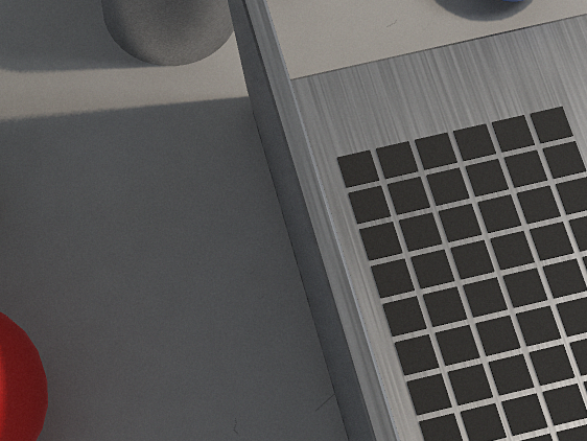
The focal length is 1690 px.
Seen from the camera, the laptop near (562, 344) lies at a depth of 762 mm.
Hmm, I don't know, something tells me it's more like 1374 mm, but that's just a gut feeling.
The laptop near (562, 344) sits 762 mm from the camera.
